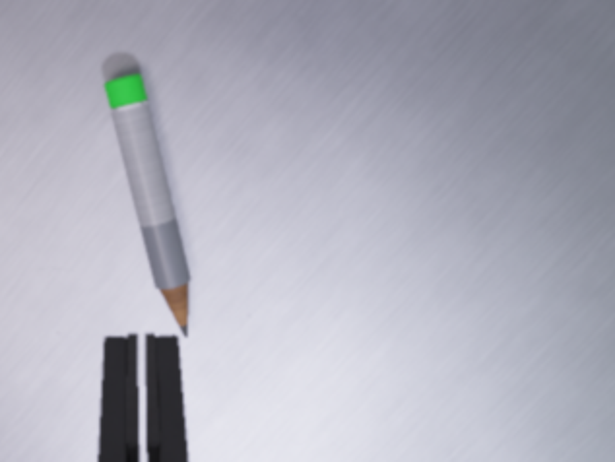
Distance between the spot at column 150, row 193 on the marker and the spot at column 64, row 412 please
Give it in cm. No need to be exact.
Estimated: 12 cm.
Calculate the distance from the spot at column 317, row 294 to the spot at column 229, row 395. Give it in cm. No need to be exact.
Straight line: 7 cm.
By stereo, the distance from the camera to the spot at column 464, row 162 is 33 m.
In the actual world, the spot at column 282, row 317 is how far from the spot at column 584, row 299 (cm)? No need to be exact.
14 cm
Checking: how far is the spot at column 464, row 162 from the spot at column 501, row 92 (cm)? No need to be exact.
3 cm
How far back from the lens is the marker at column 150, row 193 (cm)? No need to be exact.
Roughly 29 cm from the viewpoint.
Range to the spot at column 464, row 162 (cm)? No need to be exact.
Roughly 33 cm. The 33 m figure must have the wrong number or unit.
